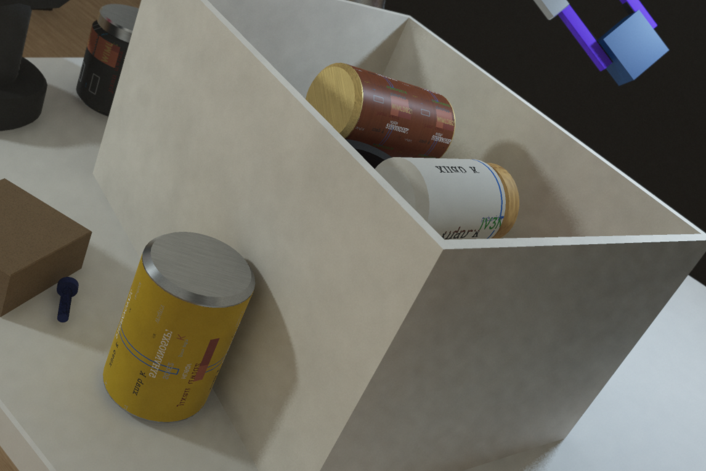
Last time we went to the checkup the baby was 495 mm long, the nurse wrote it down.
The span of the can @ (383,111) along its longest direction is 131 mm.
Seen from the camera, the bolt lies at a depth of 554 mm.
